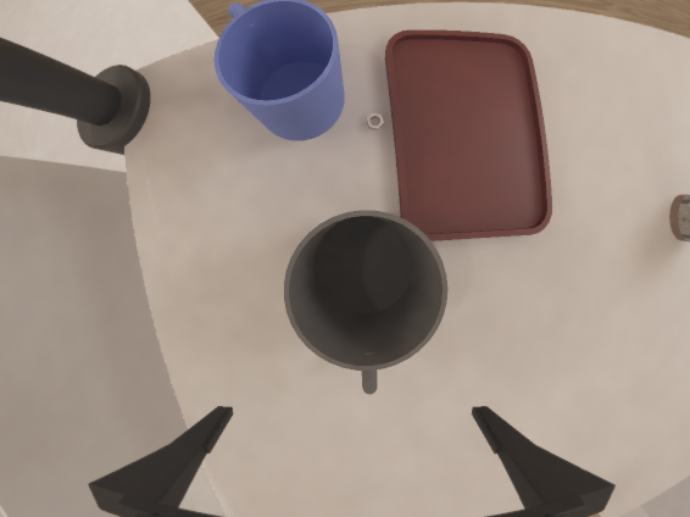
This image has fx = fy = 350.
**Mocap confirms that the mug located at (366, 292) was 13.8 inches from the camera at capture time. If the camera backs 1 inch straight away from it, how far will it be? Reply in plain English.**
That comes to 14.8 inches.

